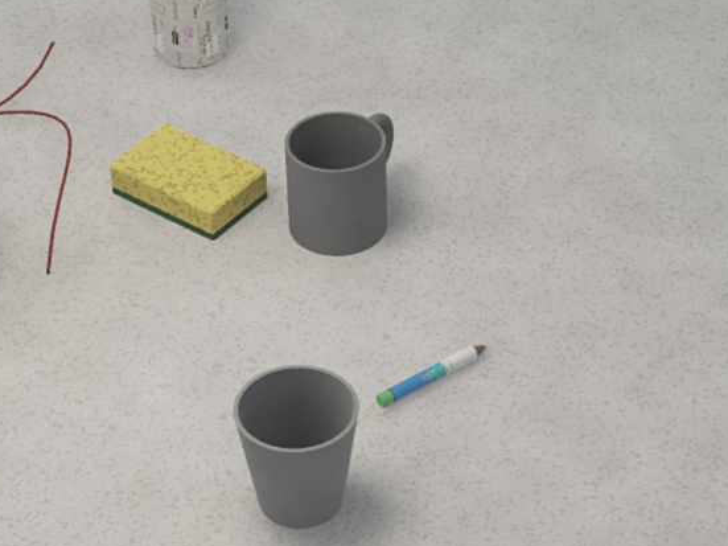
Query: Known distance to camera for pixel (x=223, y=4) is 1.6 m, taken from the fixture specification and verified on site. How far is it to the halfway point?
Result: 0.8 m
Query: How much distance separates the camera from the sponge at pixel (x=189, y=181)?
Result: 1.48 m
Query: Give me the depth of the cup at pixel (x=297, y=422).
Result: 1.29 m
